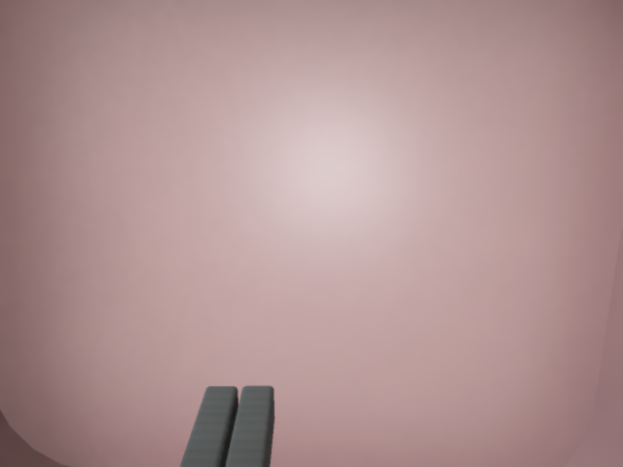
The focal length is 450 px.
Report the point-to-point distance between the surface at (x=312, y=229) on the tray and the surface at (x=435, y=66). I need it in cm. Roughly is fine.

7

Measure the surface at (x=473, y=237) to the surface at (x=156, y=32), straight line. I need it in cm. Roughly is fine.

13

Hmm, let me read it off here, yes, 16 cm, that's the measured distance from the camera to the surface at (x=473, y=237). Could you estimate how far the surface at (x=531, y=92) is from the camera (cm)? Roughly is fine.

15

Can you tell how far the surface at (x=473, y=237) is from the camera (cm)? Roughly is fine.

16

